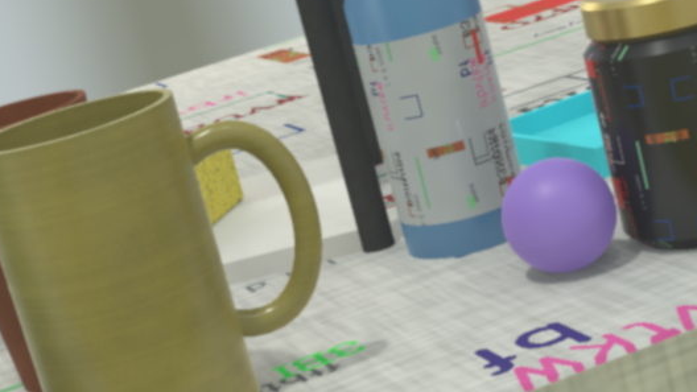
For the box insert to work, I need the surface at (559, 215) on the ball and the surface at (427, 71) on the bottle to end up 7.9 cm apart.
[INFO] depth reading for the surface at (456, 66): 69.3 cm
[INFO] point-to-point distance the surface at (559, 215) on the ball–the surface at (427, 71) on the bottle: 9.6 cm
